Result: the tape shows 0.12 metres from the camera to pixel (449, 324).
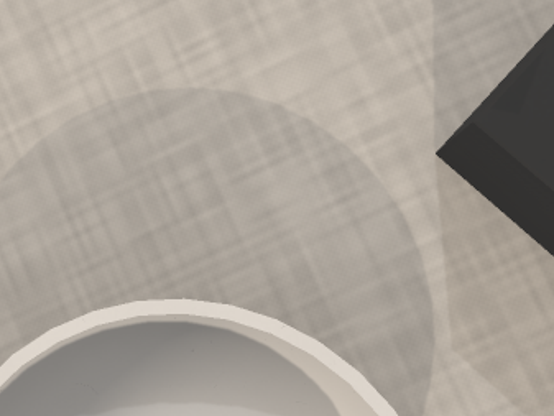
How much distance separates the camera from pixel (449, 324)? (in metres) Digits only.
0.12

